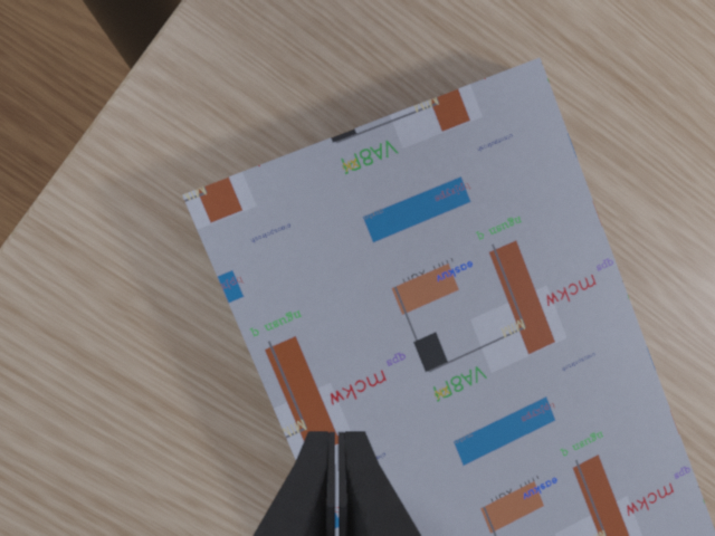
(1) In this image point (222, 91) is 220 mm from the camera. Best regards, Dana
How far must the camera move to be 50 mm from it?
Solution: 170 mm
